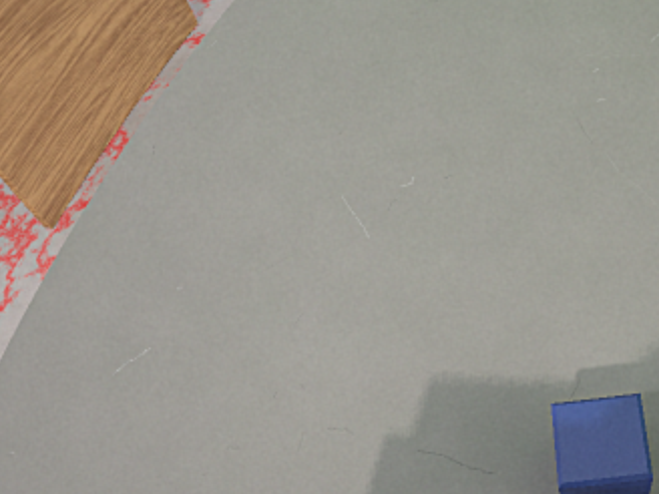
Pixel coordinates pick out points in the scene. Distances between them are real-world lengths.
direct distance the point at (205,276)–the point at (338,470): 8.3 centimeters
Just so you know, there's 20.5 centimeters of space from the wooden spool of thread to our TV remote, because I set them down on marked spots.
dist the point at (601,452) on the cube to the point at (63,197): 158.2 centimeters
